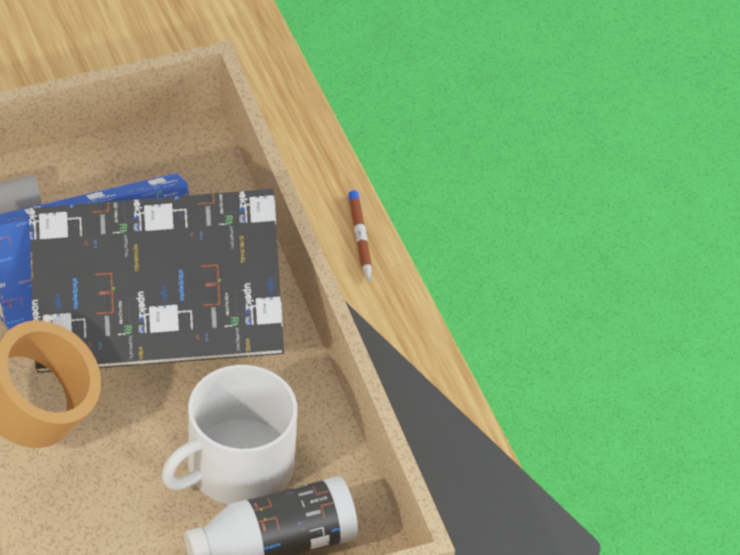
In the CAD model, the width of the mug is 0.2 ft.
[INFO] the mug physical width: 0.2 ft
